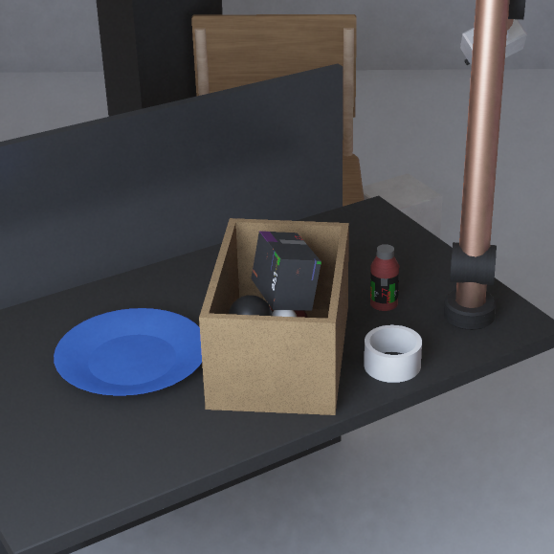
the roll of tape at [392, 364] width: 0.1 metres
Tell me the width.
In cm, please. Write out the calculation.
True size = 10.0 cm (from the question)
So the width is 10.0 cm.
